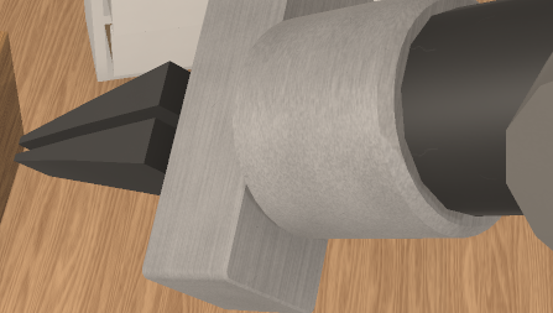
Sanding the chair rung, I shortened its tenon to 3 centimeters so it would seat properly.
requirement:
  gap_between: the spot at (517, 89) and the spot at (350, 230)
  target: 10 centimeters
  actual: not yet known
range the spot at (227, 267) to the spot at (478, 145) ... 9 centimeters.
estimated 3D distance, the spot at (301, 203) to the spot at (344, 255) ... 135 centimeters.
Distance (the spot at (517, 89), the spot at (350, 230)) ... 7 centimeters.
